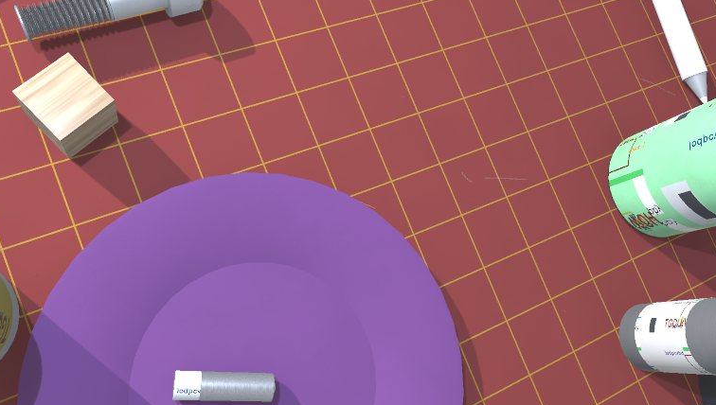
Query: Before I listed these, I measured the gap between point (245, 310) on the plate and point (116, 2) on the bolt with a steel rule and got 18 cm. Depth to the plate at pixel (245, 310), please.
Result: The depth is 34.9 cm.
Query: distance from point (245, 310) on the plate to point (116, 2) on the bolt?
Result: It's 18 cm.
